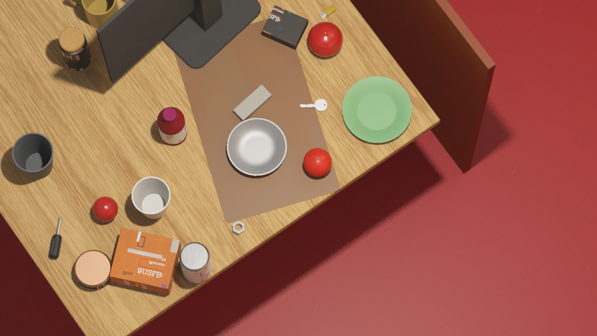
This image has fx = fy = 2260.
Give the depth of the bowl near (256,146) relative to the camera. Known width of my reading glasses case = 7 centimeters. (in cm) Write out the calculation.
True size ≈ 13.3 cm
Edge pixels: (227, 146), (286, 146)
Size in pixels = 286 - 227 = 59 px
Distance from the camera = focal length × true size / size in pixels = 2260 × 13.3 / 59 = 509.5 cm
